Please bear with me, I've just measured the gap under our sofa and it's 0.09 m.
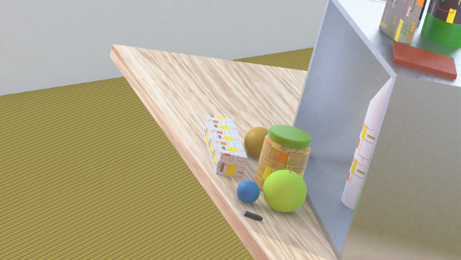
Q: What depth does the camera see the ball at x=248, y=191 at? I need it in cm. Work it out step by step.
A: Real size: about 3.9 cm
Edge pixels: (236, 191), (259, 191)
Apparent size = 259 - 236 = 23 px
Focal length: about 1590 px
Distance = focal length * real size / apparent size = 1590 * 3.9 / 23 = 269.6 cm
